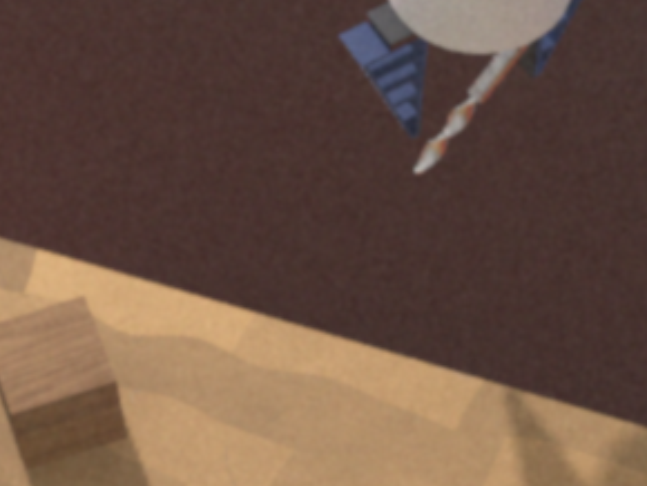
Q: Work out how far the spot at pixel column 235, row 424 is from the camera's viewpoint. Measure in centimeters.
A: Roughly 127 centimetres
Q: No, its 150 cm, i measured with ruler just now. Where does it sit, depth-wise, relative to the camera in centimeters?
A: 150 centimetres
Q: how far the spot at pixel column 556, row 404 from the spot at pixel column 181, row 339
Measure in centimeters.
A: Roughly 21 centimetres
